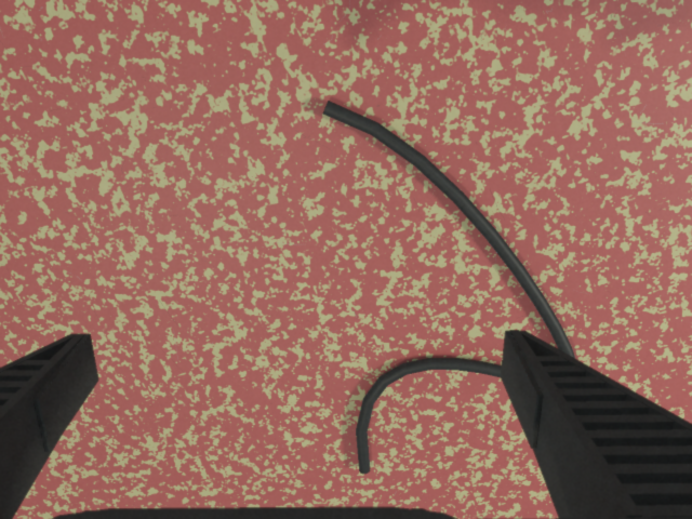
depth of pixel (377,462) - 13.2 inches
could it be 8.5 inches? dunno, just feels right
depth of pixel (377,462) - 13.2 inches
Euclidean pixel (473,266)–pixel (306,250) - 3.1 inches
